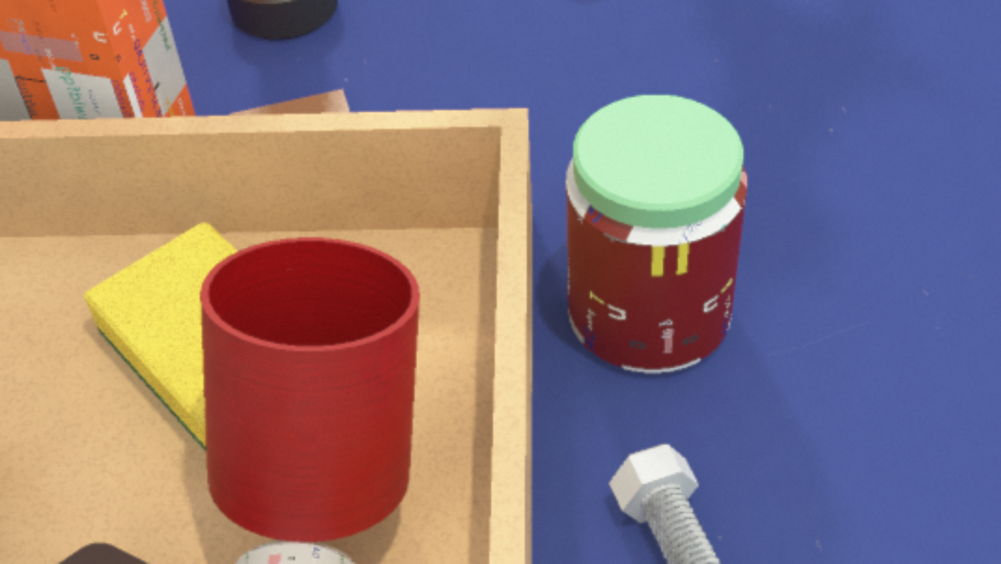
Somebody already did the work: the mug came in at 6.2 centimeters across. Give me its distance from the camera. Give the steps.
True span ≈ 6.2 cm (as stated)
Opposite edges: (204, 389), (413, 389)
Span in the image = 413 − 204 = 209 px
Focal length ≈ 1310 px
Depth = focal length × true span ÷ span in the image = 1310 × 6.2 ÷ 209 = 38.9 cm
